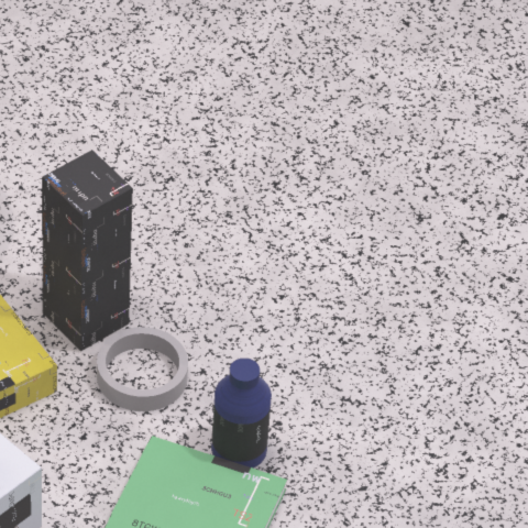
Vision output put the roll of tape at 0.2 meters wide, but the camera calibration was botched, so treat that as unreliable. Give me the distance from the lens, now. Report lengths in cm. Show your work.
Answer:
Physical size ≈ 9.2 cm
Edges: (97, 369), (187, 369)
Apparent size = 187 - 97 = 90 px
Focal length ≈ 3150 px
Depth = focal length · physical size / apparent size = 3150 · 9.2 / 90 = 322.0 cm
